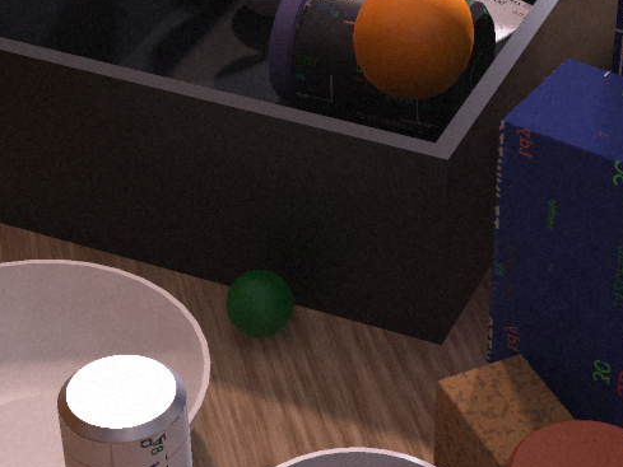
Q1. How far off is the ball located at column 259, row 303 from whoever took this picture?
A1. About 0.991 m

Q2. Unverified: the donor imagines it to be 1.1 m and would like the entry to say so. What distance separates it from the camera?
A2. About 0.991 m

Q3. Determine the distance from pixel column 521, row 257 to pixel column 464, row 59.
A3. About 0.197 m

